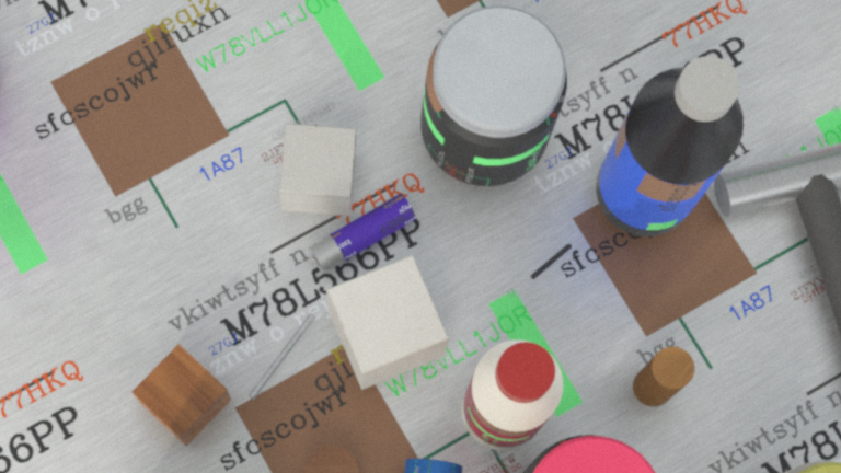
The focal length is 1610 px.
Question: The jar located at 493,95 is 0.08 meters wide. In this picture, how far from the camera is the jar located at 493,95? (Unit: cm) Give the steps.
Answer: Actual size: about 8.0 cm (given)
Edge pixels: (427, 71), (556, 120)
Apparent size = sqrt((556 - 427)^2 + (120 - 71)^2) = 138 px
Distance = focal length * actual size / apparent size = 1610 * 8.0 / 138 = 93.3 cm
